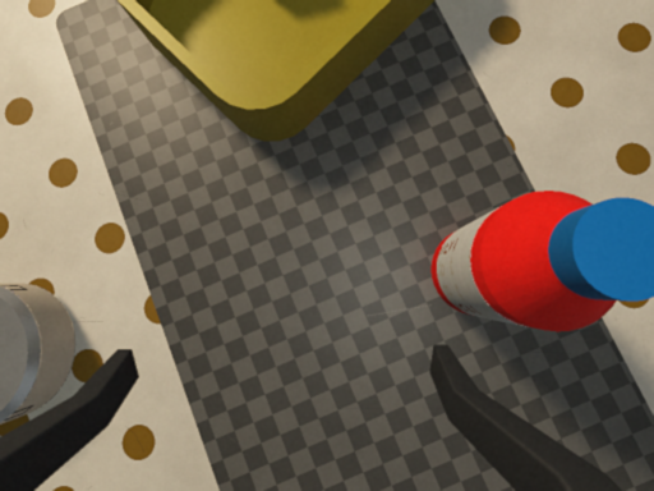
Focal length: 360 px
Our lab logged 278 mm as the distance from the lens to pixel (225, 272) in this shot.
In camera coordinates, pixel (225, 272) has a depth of 278 mm.
